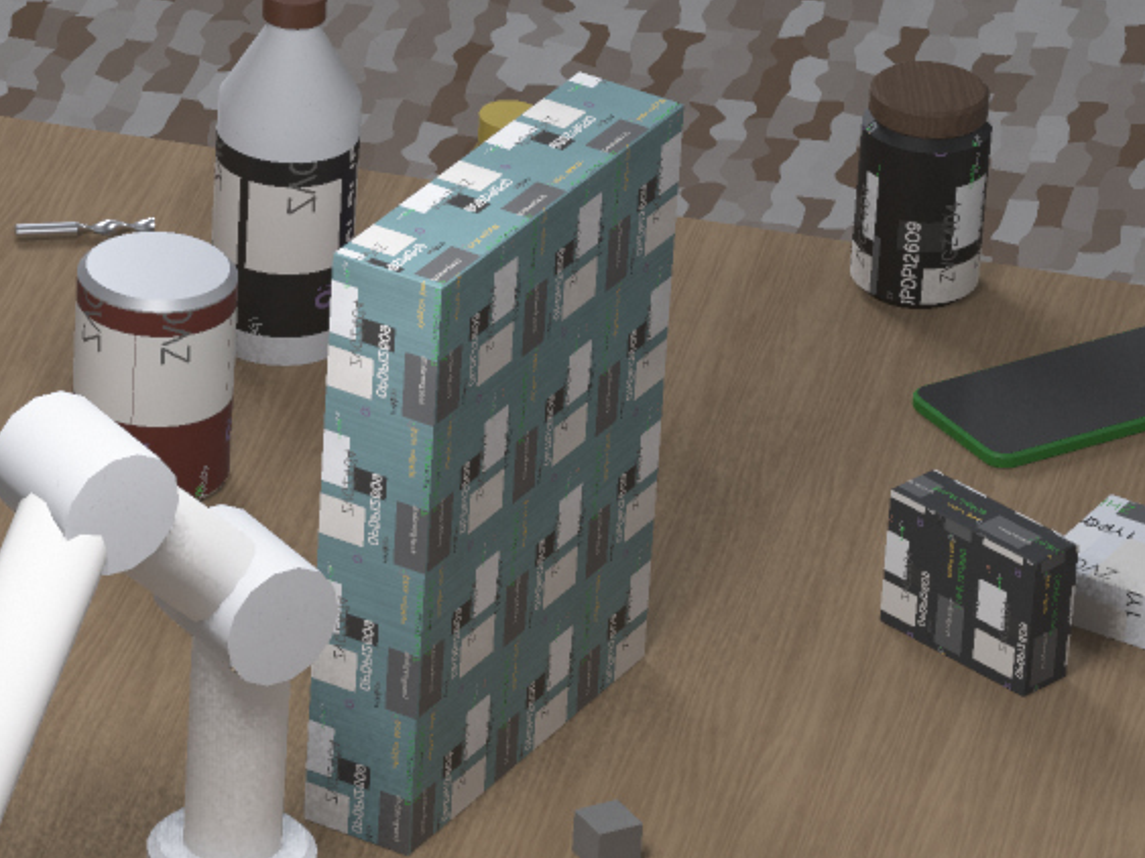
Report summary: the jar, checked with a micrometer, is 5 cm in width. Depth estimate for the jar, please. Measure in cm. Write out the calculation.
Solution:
Physical span ~ 5.0 cm (your figure)
Edge pixels: (856, 179), (984, 190)
Apparent span = sqrt((984 - 856)**2 + (190 - 179)**2) = 128 px
Focal length ~ 9020 px
Distance = focal length * physical span / apparent span = 9020 * 5.0 / 128 = 352.3 cm
